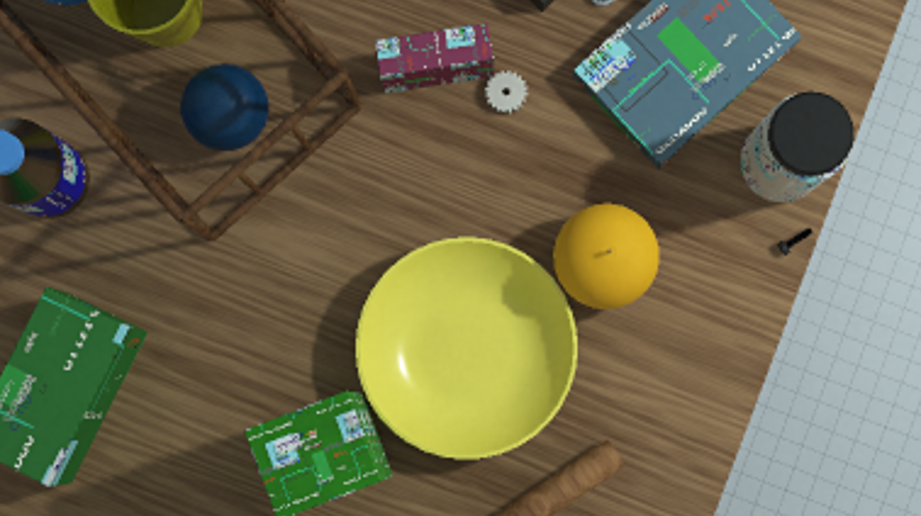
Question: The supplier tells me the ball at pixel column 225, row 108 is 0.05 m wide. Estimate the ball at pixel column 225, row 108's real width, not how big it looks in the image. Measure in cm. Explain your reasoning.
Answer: Real size ≈ 5.0 cm (given)
No estimate is needed, so the answer is 5.0 cm.
